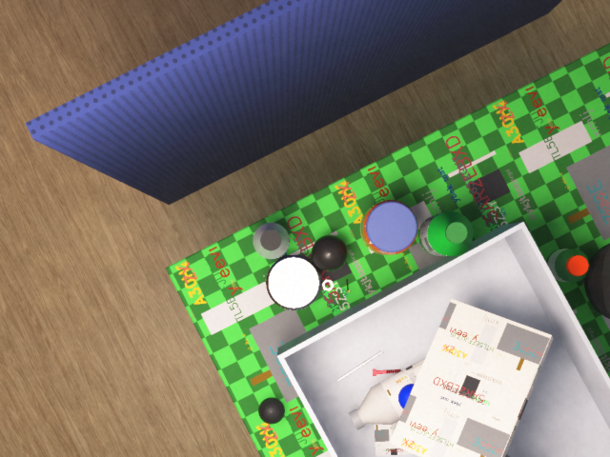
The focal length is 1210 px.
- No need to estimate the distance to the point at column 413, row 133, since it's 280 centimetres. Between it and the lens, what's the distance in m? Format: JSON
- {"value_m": 2.8}
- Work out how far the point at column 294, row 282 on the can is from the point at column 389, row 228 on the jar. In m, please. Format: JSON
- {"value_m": 0.18}
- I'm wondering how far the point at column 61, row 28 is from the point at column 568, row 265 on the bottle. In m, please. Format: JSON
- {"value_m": 1.49}
